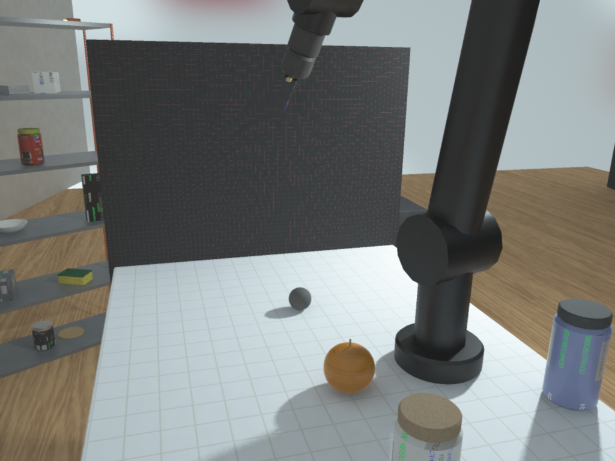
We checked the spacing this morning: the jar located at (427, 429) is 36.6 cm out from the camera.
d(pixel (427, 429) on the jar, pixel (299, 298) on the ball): 33.9 cm
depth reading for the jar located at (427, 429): 36.6 cm
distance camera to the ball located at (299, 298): 68.8 cm
